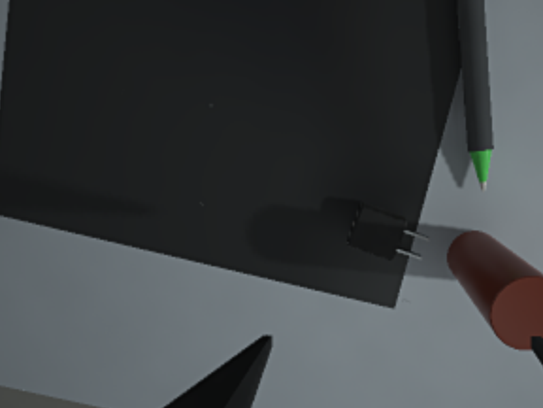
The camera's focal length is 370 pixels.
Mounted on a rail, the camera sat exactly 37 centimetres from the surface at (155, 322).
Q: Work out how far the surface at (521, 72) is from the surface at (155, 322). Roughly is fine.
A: 38 centimetres
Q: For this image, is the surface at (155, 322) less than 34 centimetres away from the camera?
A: no
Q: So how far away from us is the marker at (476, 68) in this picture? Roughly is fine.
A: 25 centimetres
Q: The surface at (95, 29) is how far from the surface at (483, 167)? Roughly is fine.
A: 33 centimetres
